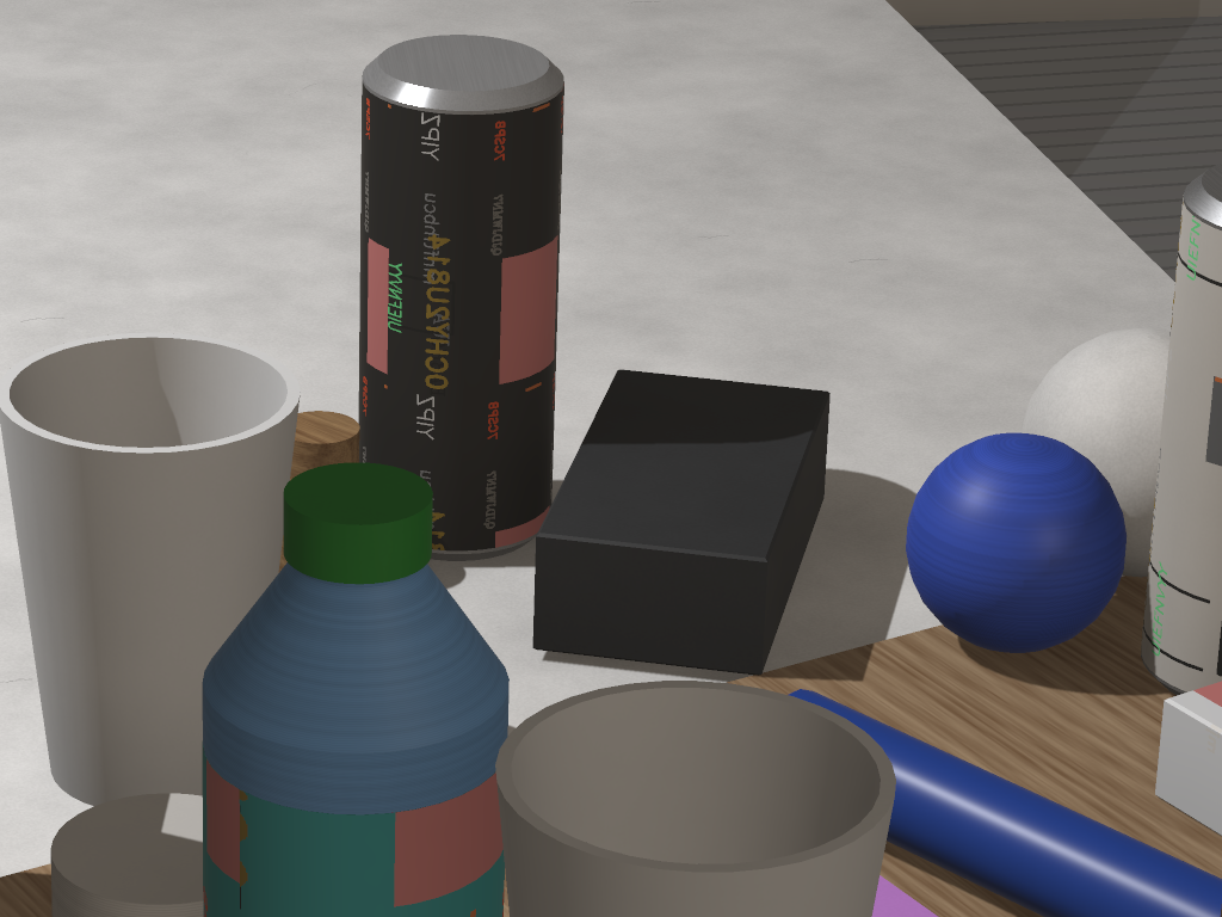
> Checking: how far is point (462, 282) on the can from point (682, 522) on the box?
I get 0.087 m.
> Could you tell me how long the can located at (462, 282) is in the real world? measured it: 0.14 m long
That's given as 0.14 m.
